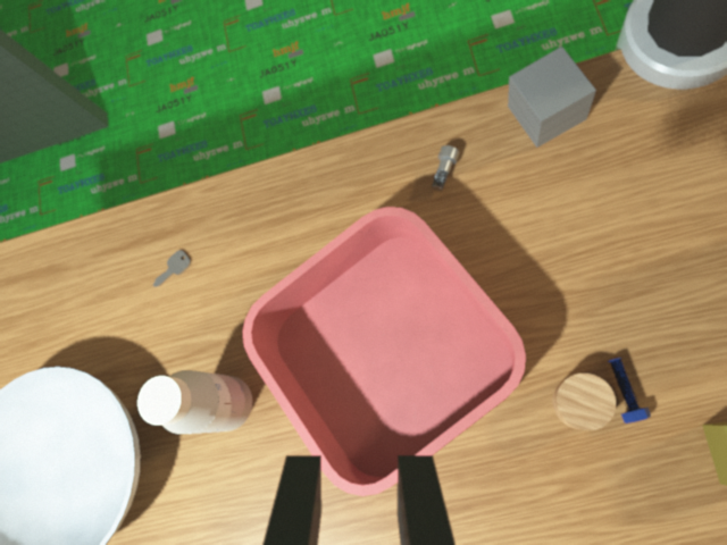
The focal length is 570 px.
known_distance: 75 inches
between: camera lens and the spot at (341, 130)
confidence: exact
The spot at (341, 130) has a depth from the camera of 75 inches.
